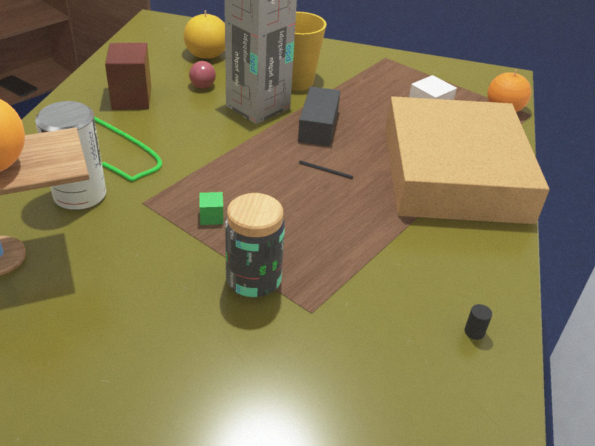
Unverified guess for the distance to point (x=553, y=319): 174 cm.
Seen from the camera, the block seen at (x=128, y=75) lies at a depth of 97 cm.
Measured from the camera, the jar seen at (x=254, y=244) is 67 cm away.
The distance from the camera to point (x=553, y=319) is 171 cm.
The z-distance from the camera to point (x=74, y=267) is 74 cm.
